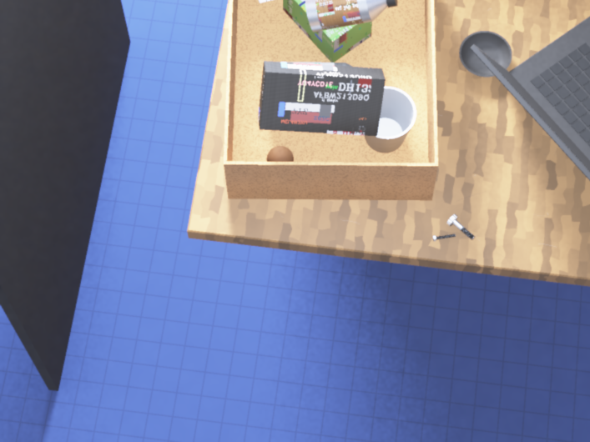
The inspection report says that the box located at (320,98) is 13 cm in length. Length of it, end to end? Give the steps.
Physical size = 13.0 cm (from the question)
So the length is 13.0 cm.
